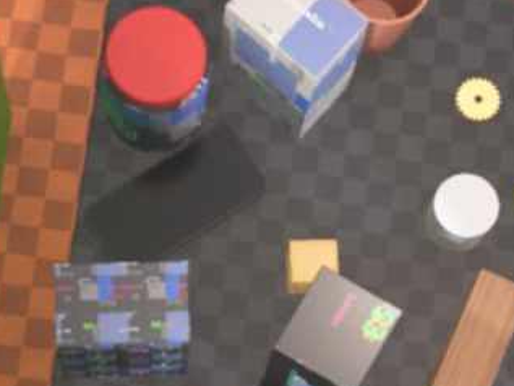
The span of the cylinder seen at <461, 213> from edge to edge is 5 centimetres.
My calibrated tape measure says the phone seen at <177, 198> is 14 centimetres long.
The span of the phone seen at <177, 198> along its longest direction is 14 centimetres.
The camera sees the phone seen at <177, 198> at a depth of 150 centimetres.
